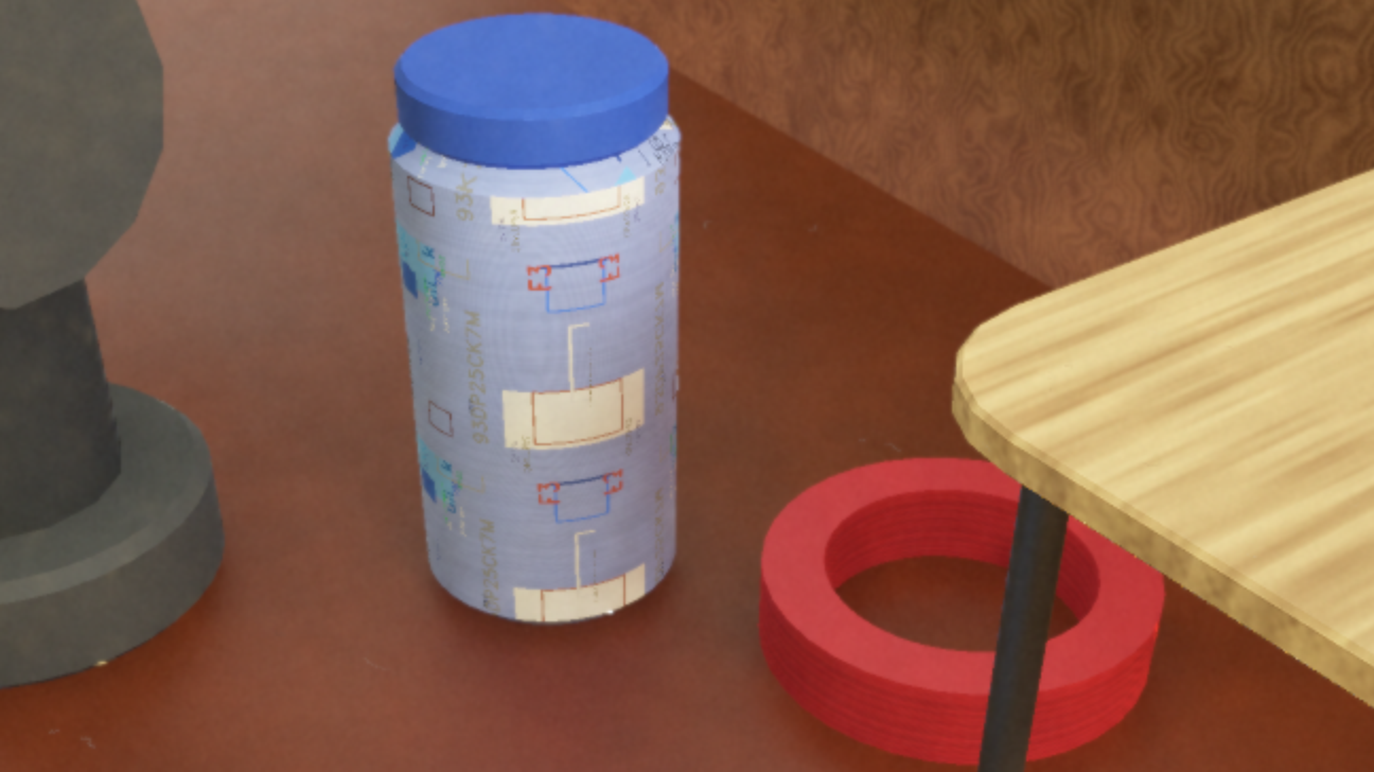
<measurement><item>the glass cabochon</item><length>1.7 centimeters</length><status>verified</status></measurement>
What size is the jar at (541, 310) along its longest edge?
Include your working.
Distance from the camera ≈ 47.5 cm
Endpoints: (533, 15), (533, 622)
Apparent size = 622 - 15 = 607 px
Focal length ≈ 1770 px
True size = distance from the camera · apparent size / focal length = 47.5 · 607 / 1770 = 16.3 cm
